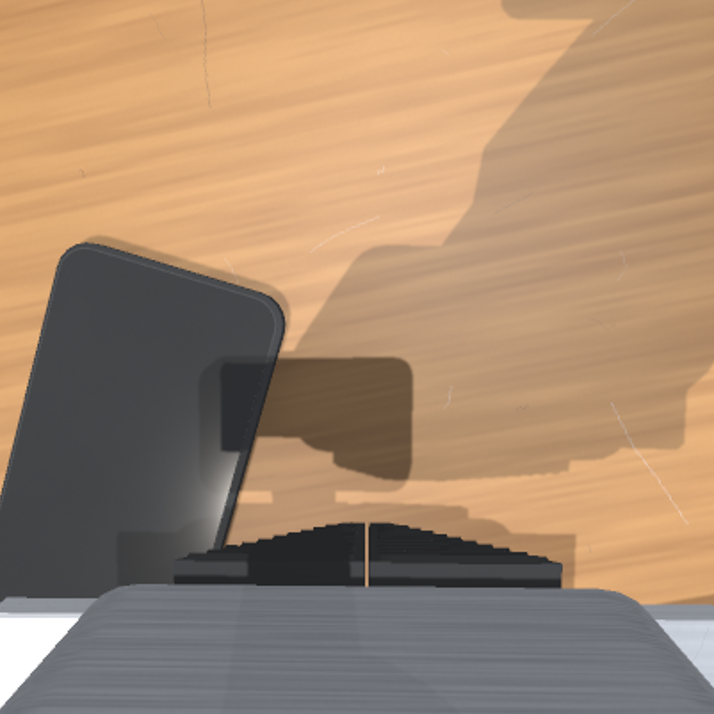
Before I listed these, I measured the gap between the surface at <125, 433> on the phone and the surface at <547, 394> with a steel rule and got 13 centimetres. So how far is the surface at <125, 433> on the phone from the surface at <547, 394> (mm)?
130 millimetres
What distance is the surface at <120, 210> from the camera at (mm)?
Depth: 196 millimetres.
